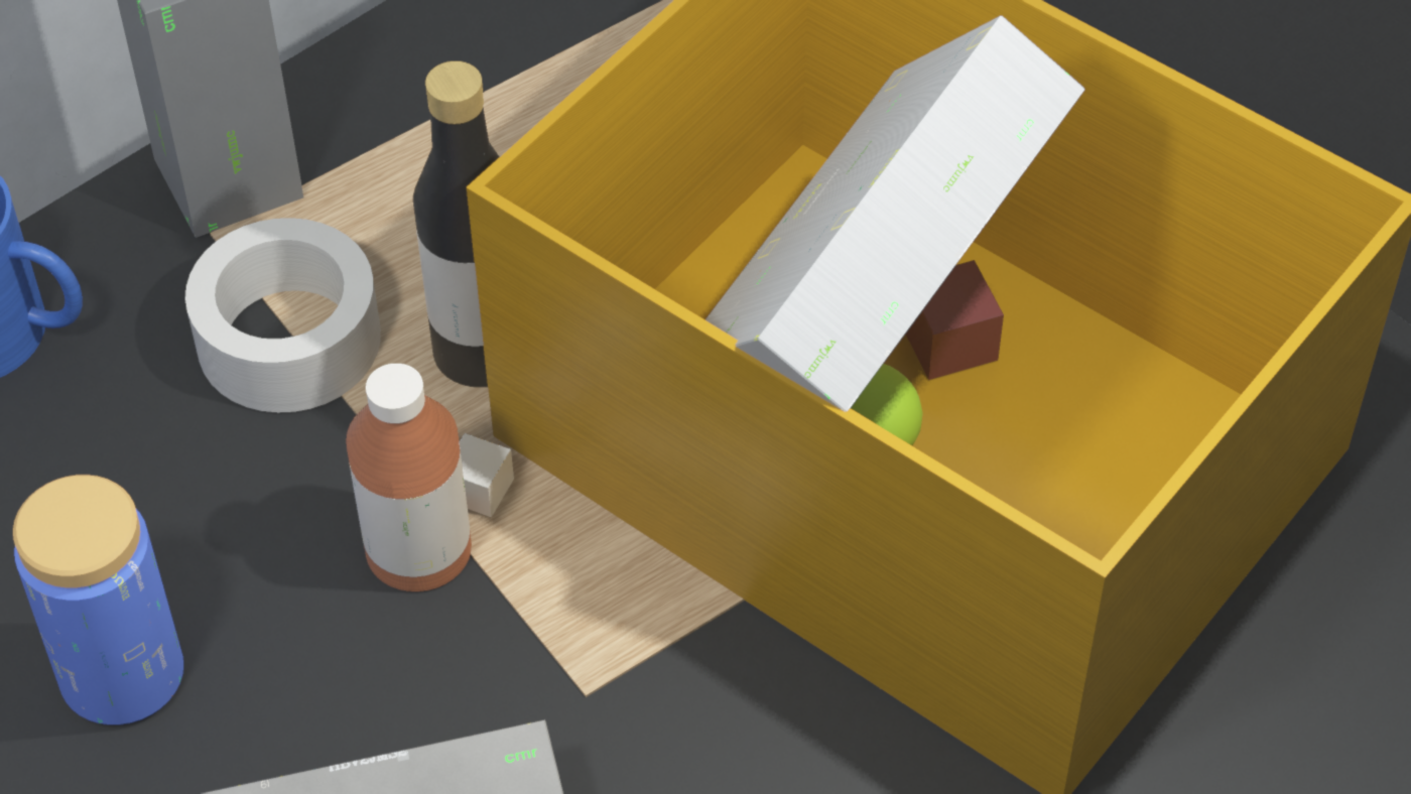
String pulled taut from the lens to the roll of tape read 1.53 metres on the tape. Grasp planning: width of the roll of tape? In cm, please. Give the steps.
Distance from the camera: about 153.0 cm (your figure)
Opposite edges: (192, 330), (375, 299)
Size in pixels = sqrt((375 - 192)^2 + (330 - 299)^2) = 186 px
Focal length: about 2860 px
Physical size = distance from the camera * size in pixels / focal length = 153.0 * 186 / 2860 = 10.0 cm
